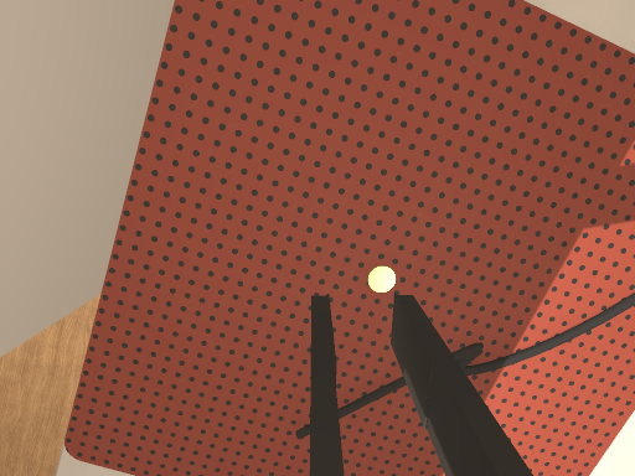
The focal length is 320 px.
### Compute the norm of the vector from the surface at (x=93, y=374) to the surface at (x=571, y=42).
383 mm

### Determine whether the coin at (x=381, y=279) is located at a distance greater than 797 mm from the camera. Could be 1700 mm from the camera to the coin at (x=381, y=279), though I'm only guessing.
No

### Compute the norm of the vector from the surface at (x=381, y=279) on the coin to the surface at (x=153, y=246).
154 mm

